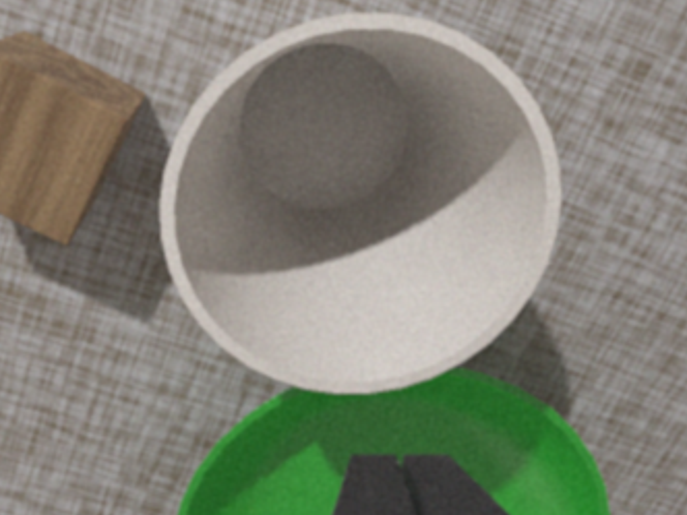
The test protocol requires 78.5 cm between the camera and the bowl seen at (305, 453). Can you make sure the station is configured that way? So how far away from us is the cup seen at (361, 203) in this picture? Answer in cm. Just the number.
26.2
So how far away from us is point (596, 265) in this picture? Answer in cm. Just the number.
28.9
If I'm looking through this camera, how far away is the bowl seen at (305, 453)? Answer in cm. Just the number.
30.1
